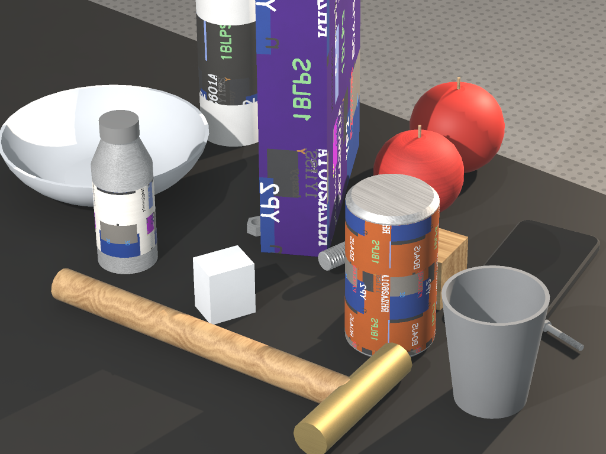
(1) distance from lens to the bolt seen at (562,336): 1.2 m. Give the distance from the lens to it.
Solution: 1.2 m
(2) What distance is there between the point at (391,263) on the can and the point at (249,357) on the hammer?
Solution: 0.1 m
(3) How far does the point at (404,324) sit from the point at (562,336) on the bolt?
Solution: 0.1 m
